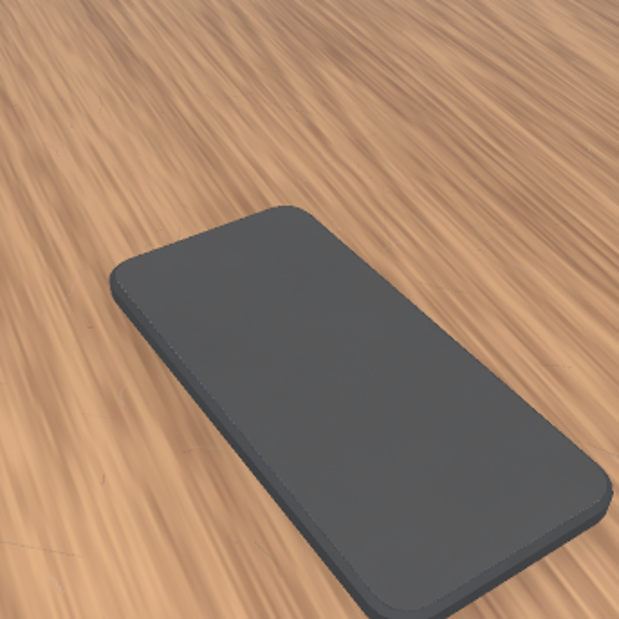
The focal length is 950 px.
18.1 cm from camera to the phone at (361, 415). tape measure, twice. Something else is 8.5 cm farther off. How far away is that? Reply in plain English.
That would be 26.6 cm.

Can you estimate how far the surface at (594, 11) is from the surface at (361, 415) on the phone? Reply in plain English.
In the real scene, the surface at (361, 415) on the phone and the surface at (594, 11) are separated by 22.3 cm, point to point.

